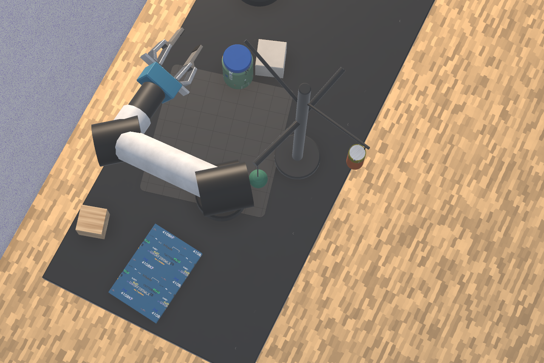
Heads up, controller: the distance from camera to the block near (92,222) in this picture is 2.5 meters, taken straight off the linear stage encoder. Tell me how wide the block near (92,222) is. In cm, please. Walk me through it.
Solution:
Distance ≈ 250.0 cm (your figure)
Endpoints: (77, 218), (107, 225)
Span in pixels = √((107 - 77)² + (225 - 218)²) = 31 px
Focal length ≈ 1150 px
Actual span = distance × span in pixels / focal length = 250.0 × 31 / 1150 = 6.7 cm
